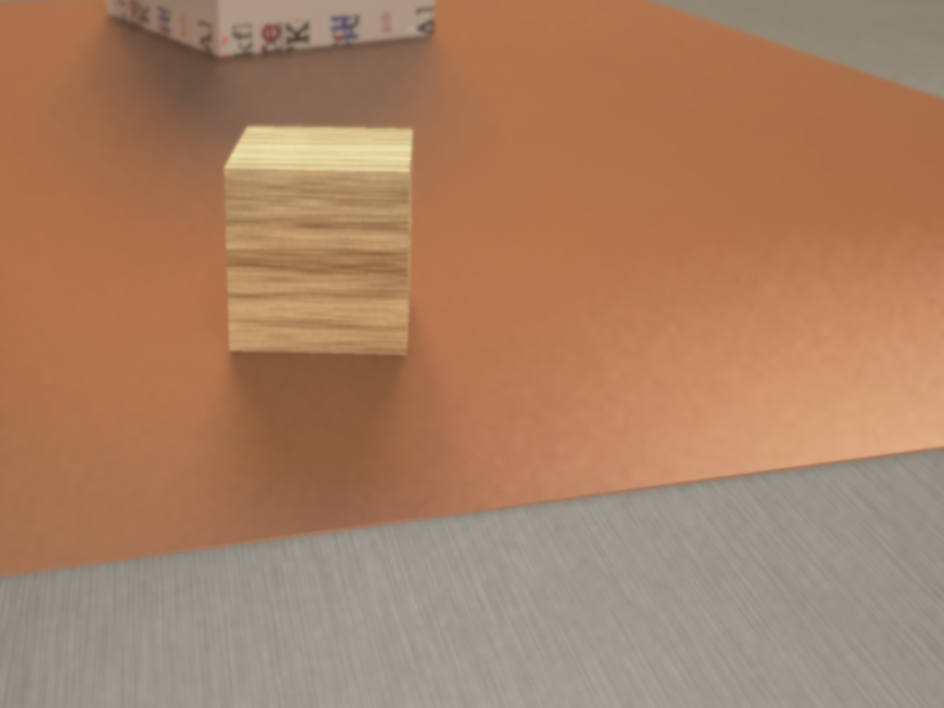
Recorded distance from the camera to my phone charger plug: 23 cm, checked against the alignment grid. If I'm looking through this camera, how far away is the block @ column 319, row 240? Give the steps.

Physical size ~ 3.1 cm
Edge pixels: (226, 238), (410, 241)
Apparent size = sqrt((410 - 226)**2 + (241 - 238)**2) = 184 px
Focal length ~ 1380 px
Depth = focal length * physical size / apparent size = 1380 * 3.1 / 184 = 23.2 cm
